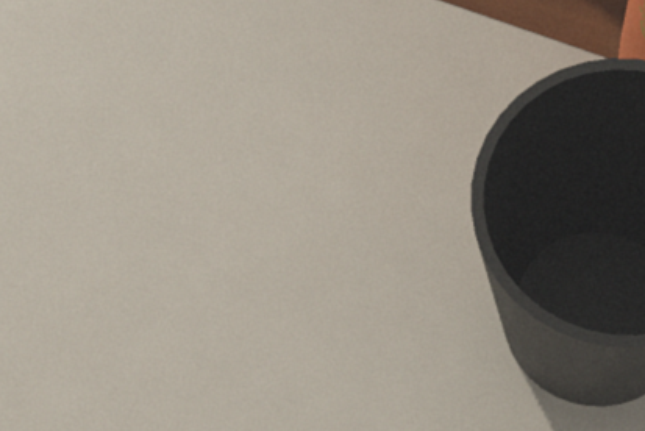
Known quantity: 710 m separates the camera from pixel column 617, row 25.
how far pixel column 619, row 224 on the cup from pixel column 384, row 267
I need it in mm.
My estimate is 65 millimetres.
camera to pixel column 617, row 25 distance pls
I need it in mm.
710 m can't be right. It looks like about 714 millimetres.
